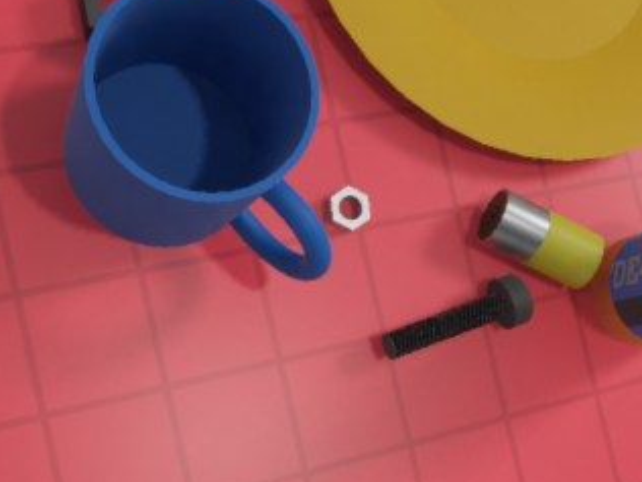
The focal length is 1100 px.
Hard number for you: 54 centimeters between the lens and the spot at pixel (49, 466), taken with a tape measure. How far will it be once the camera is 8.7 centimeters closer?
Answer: 45.3 centimeters
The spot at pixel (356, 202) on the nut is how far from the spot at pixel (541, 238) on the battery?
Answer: 10.5 centimeters
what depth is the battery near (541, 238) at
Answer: 60.3 centimeters
